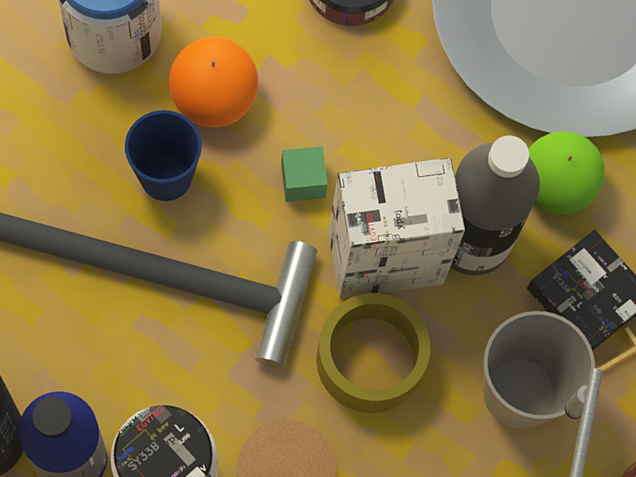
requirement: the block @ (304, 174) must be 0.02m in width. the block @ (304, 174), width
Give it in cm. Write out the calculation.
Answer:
Depth ≈ 159.4 cm
Edges: (282, 176), (325, 171)
Size in pixels = √((325 − 282)² + (176 − 171)²) = 43 px
Focal length ≈ 1810 px
Real size = depth × size in pixels ÷ focal length = 159.4 × 43 ÷ 1810 = 3.8 cm
